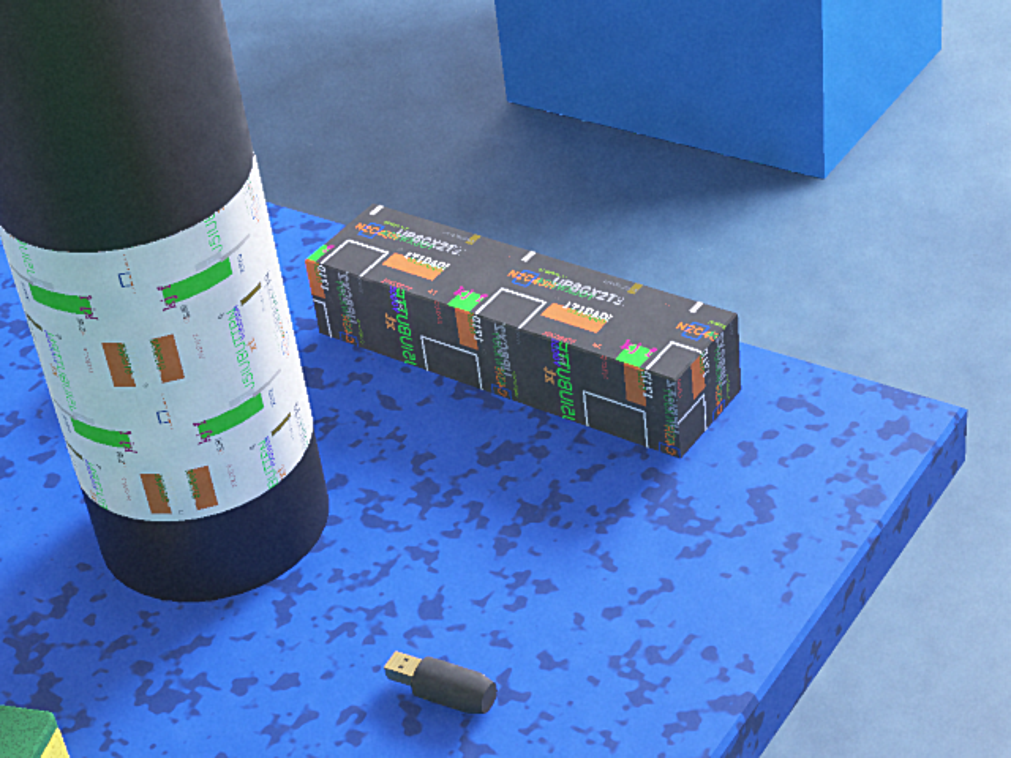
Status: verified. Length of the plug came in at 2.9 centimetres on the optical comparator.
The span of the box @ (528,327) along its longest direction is 13.6 centimetres.
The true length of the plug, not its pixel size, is 2.9 centimetres.
